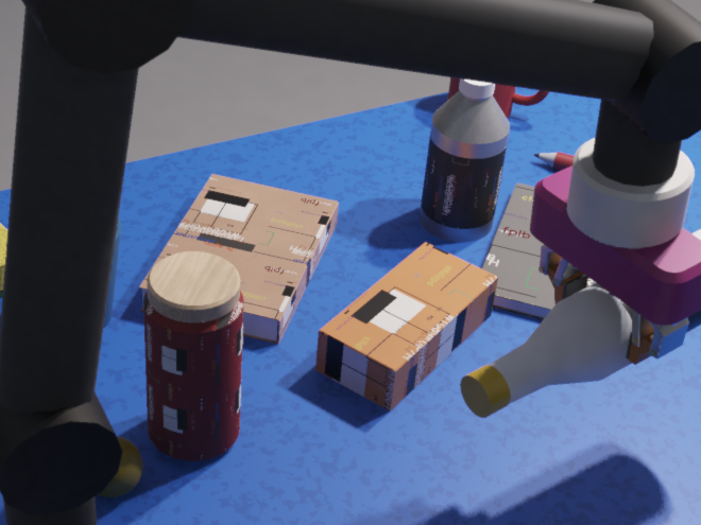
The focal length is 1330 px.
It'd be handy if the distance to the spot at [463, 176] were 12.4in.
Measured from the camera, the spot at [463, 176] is 45.3in away.
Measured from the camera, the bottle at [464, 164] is 45in away.
